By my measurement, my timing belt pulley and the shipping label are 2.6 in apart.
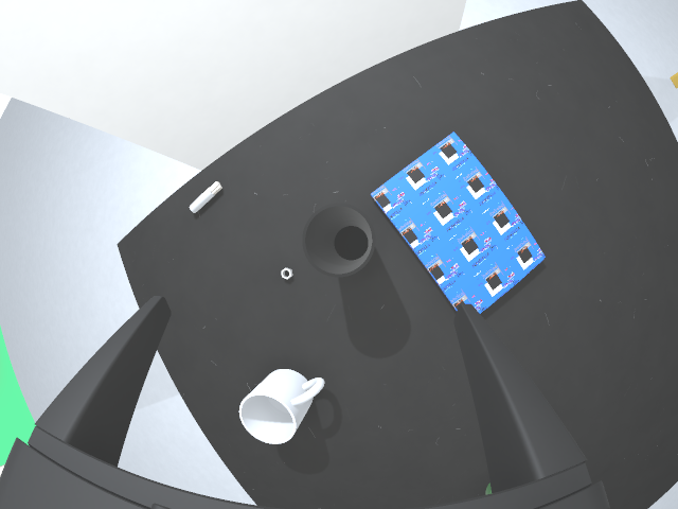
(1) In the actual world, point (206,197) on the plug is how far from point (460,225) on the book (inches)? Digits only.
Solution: 13.2
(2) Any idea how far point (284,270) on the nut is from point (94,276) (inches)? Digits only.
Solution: 74.4
